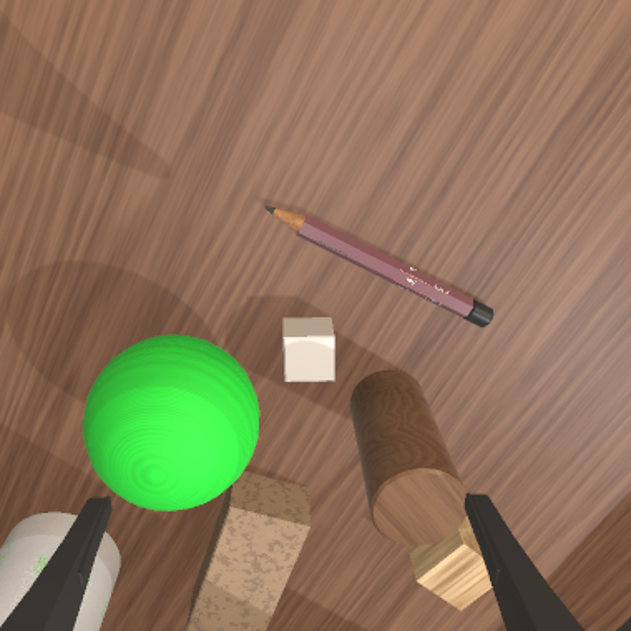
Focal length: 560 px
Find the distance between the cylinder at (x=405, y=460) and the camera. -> Roughly 190 mm.
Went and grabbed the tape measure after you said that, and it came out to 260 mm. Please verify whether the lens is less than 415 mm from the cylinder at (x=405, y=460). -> yes
